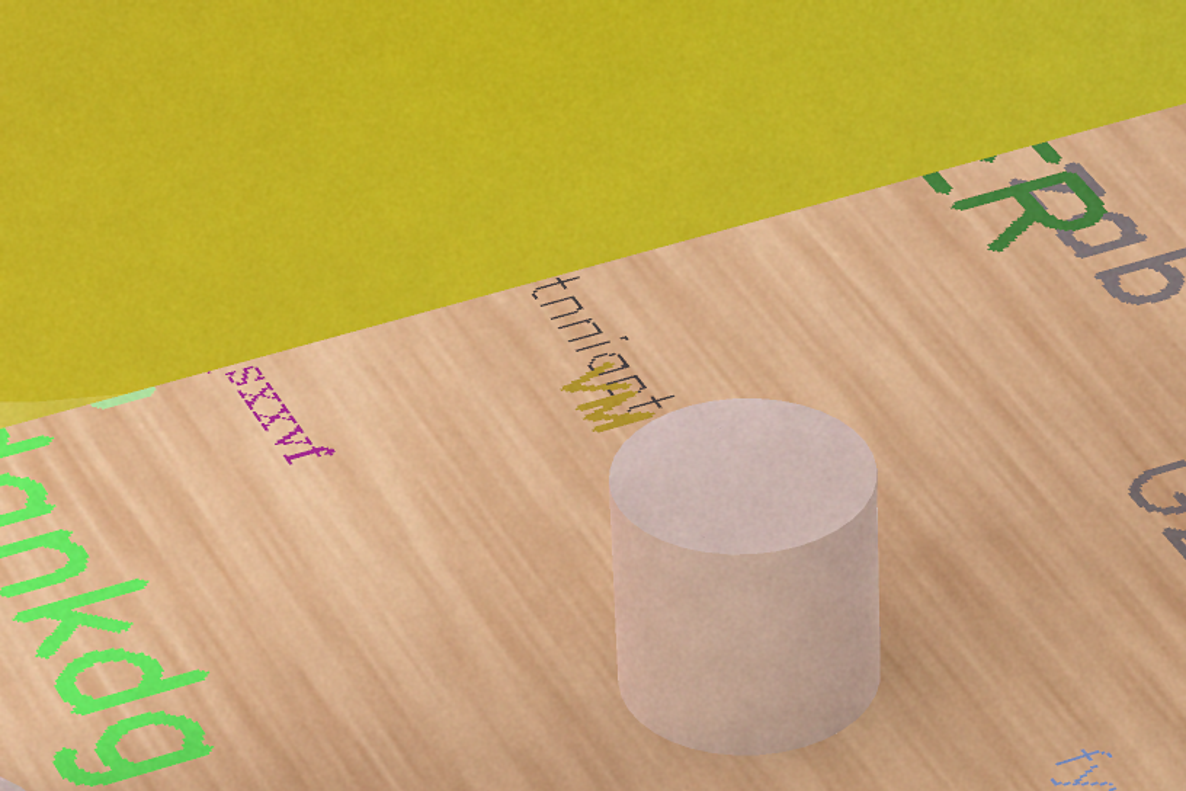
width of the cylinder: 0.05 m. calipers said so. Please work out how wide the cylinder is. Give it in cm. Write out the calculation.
Physical size ≈ 5.0 cm (from the question)
So the width is 5.0 cm.
